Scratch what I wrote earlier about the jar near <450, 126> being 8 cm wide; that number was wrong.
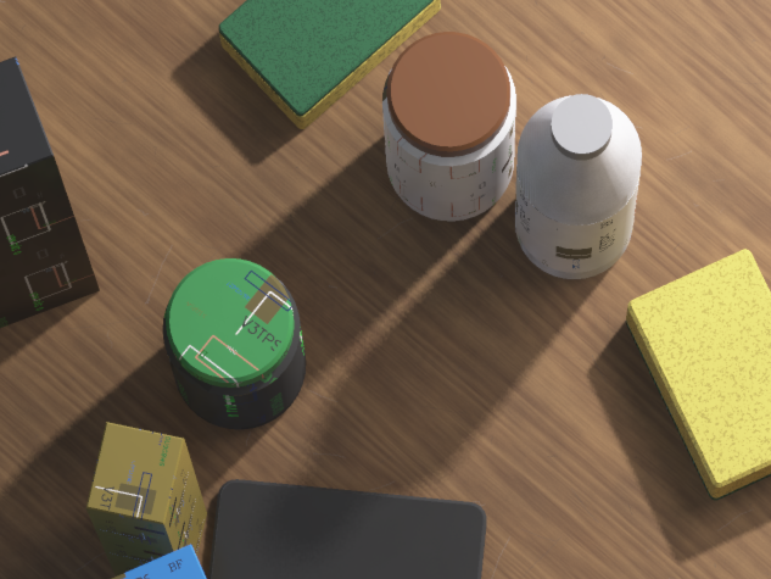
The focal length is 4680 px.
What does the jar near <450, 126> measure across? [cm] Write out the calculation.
Distance ≈ 236.1 cm
Opposite edges: (384, 126), (514, 126)
Span in the image = 514 − 384 = 130 px
Actual span = distance × span in the image / focal length = 236.1 × 130 / 4680 = 6.6 cm
